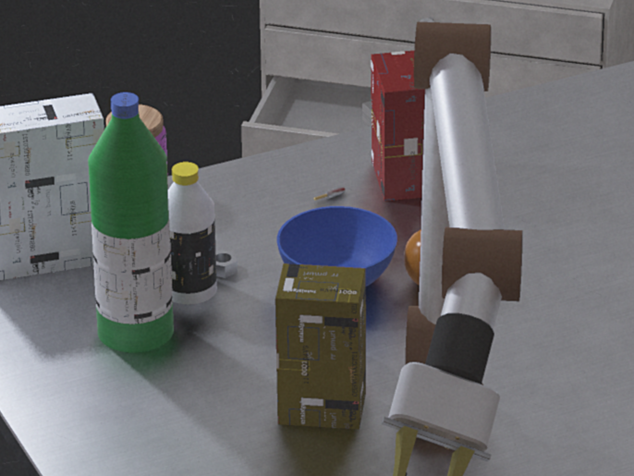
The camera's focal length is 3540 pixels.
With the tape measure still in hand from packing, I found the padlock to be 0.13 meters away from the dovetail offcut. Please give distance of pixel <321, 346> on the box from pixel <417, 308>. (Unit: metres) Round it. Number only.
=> 0.1
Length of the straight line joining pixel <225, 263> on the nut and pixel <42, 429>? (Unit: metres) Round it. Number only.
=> 0.4
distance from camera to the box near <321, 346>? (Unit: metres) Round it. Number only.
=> 3.9
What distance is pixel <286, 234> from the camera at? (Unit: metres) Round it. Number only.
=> 4.2
